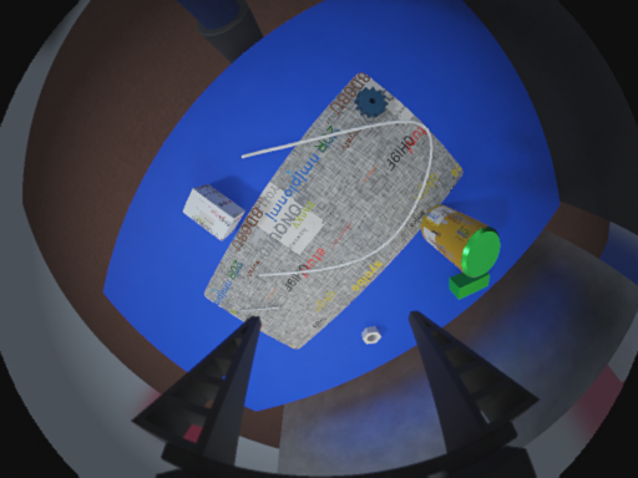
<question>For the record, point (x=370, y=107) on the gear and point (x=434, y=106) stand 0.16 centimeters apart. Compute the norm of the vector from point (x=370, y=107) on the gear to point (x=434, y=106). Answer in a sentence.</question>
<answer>It looks closer to 11 centimeters, so I'd double-check that 0.16 centimeters.</answer>
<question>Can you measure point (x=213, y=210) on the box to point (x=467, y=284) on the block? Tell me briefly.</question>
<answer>Roughly 43 centimeters in a straight line.</answer>
